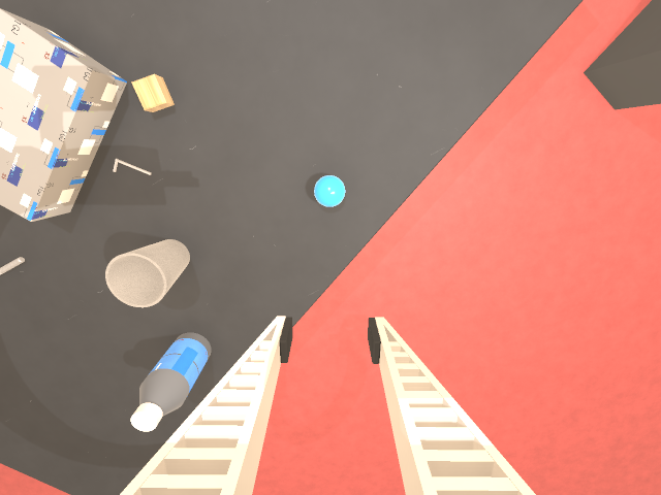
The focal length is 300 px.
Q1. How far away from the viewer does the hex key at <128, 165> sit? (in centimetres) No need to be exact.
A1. 39

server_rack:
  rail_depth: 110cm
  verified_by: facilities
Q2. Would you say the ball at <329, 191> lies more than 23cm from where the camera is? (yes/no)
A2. Yes.

